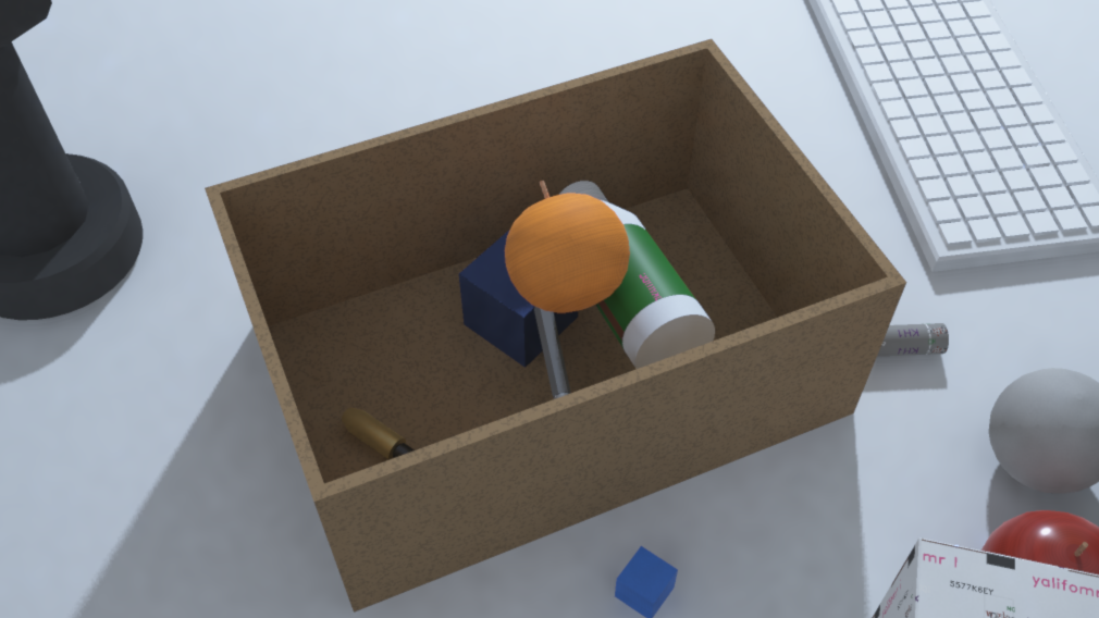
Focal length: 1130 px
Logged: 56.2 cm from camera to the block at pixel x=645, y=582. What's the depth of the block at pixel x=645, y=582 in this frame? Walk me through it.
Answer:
Depth ~ 56.2 cm (as stated)
So the depth is 56.2 cm.
